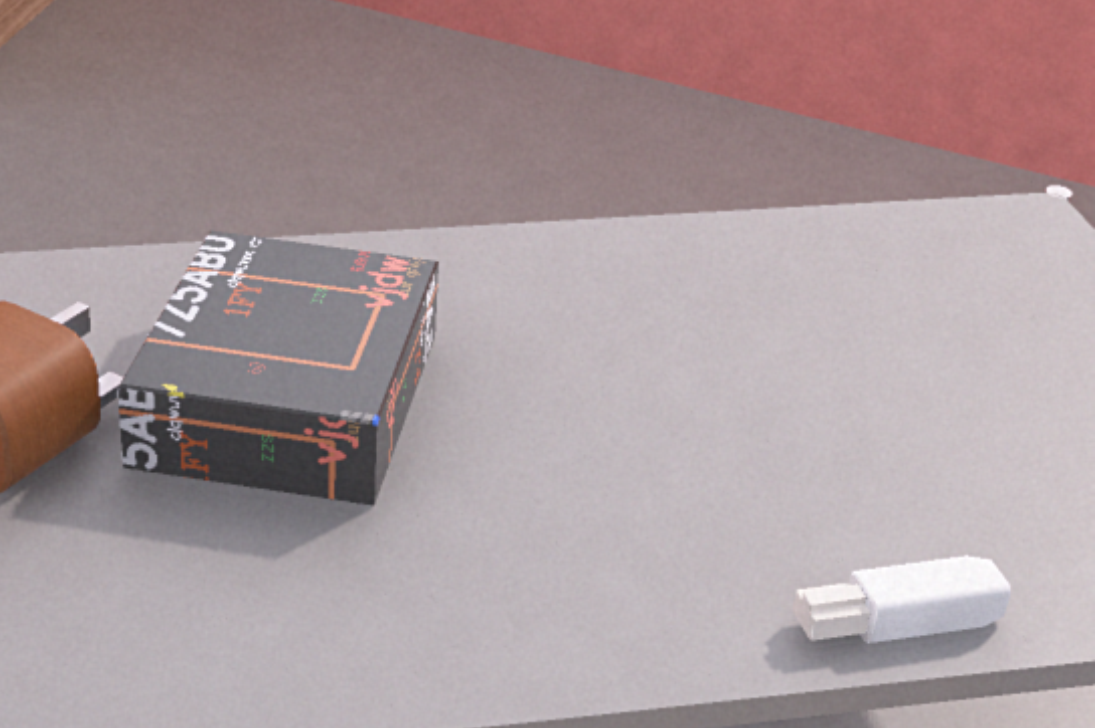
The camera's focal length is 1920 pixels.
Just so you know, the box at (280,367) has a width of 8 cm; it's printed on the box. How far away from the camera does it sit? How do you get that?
True size = 8.0 cm (your figure)
Endpoints: (144, 344), (417, 385)
Apparent size = √((417 - 144)² + (385 - 344)²) = 276 px
Depth = focal length · true size / apparent size = 1920 · 8.0 / 276 = 55.7 cm
